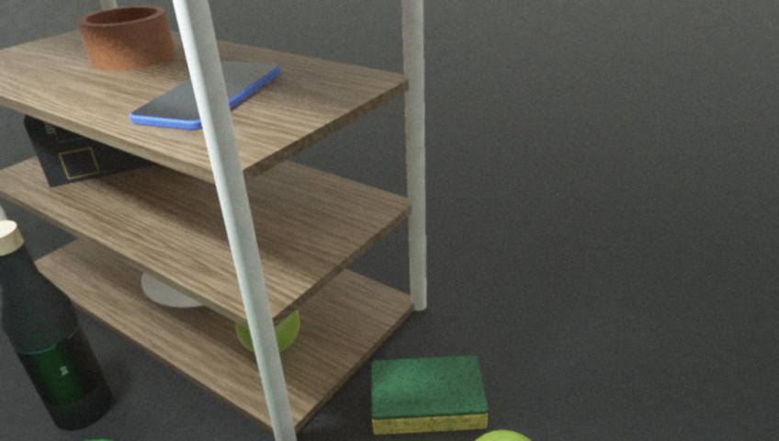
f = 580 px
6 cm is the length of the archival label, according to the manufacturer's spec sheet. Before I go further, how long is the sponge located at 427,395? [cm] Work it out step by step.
Distance ≈ 58.9 cm
Edges: (371, 397), (484, 391)
Size in pixels = sqrt((484 - 371)^2 + (397 - 391)^2) = 113 px
Actual size = distance * size in pixels / focal length = 58.9 * 113 / 580 = 11.5 cm
